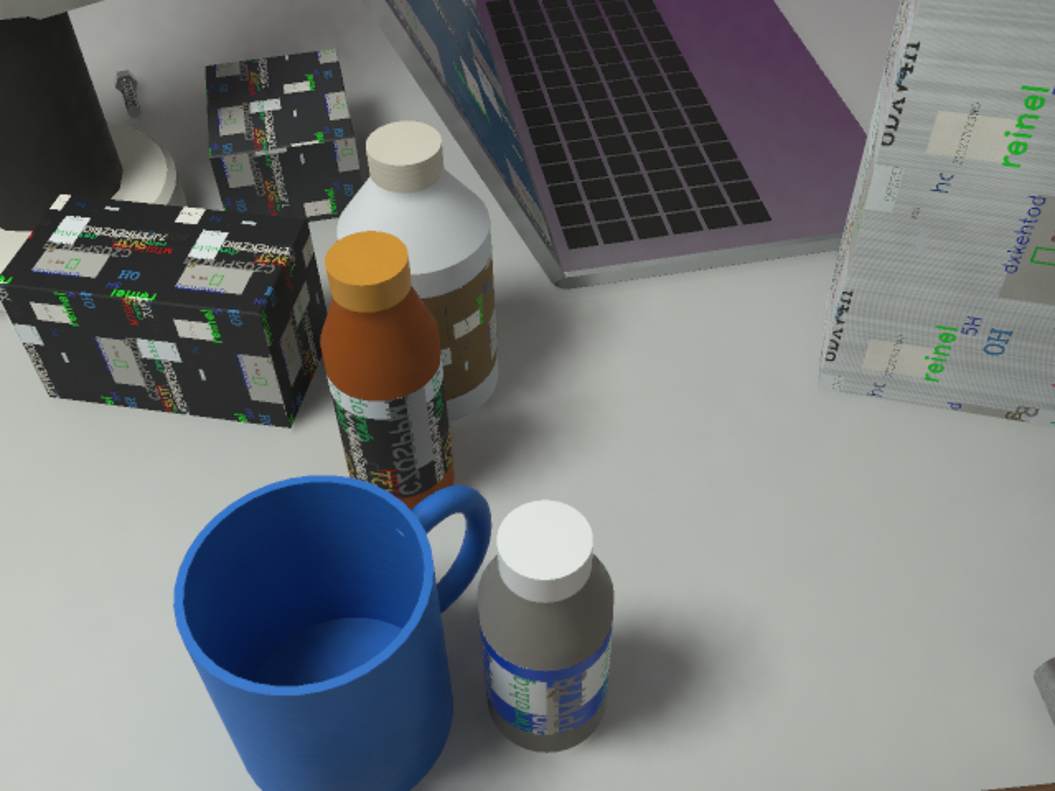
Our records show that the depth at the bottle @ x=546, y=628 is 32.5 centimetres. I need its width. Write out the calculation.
Distance = 32.5 cm (your figure)
Edges: (480, 627), (610, 627)
Apparent span = 610 - 480 = 130 px
Focal length ≈ 1100 px
Real span = distance × apparent span / focal length = 32.5 × 130 / 1100 = 3.8 cm
